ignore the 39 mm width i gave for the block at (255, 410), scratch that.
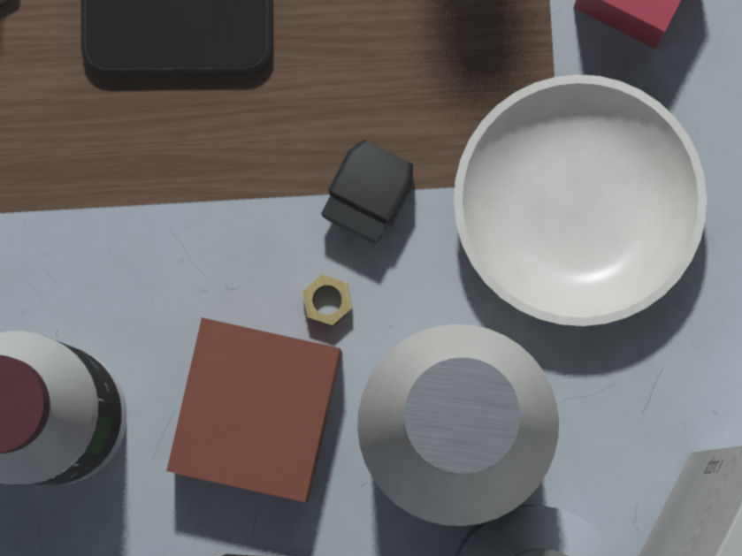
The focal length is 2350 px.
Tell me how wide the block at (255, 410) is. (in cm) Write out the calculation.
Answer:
Distance ≈ 81.1 cm
Edges: (184, 394), (325, 425)
Apparent size = √((325 − 184)² + (425 − 394)²) = 144 px
Actual size = distance × apparent size ÷ focal length = 81.1 × 144 ÷ 2350 = 5.0 cm
